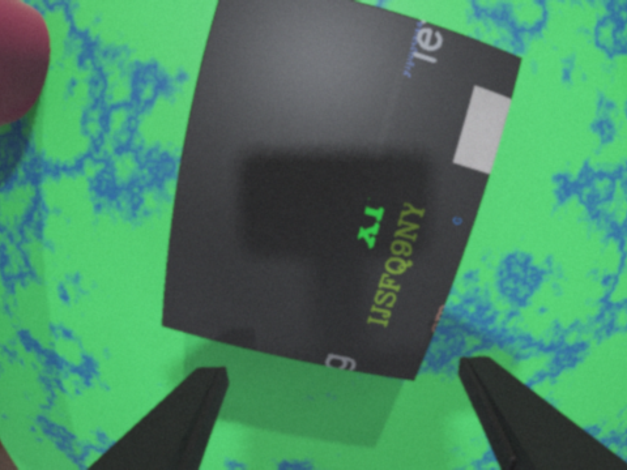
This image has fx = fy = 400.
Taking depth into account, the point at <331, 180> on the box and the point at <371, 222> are 19 mm apart.
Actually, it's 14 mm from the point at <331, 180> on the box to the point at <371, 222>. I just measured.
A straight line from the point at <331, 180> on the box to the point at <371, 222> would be 14 mm long.
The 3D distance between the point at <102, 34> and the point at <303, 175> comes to 82 mm.
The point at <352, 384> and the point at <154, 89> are 118 mm apart.
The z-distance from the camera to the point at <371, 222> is 96 mm.
